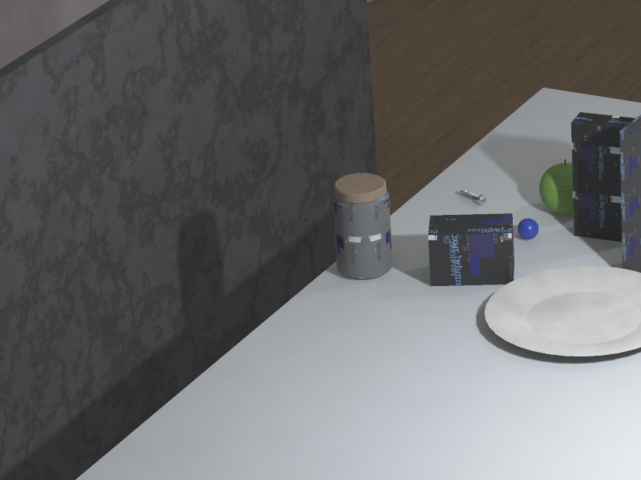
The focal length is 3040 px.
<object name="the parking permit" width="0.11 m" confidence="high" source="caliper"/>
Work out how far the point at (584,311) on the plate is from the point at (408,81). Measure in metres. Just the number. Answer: 3.19
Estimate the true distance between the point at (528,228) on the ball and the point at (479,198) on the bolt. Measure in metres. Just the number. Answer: 0.14
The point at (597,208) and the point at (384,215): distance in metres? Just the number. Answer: 0.31
